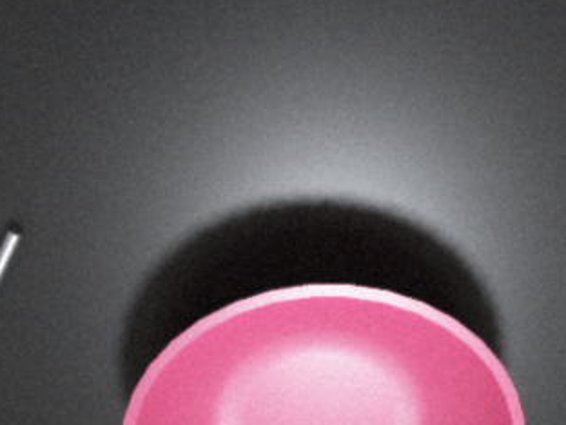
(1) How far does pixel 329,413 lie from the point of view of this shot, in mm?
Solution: ~229 millimeters
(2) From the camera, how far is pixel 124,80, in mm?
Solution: ~194 millimeters
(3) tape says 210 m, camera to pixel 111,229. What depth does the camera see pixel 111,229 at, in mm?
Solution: Roughly 210 millimeters. The 210 m figure must have the wrong number or unit.
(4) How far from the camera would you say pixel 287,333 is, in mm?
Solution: ~217 millimeters
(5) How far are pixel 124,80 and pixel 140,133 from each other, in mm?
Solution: ~13 millimeters
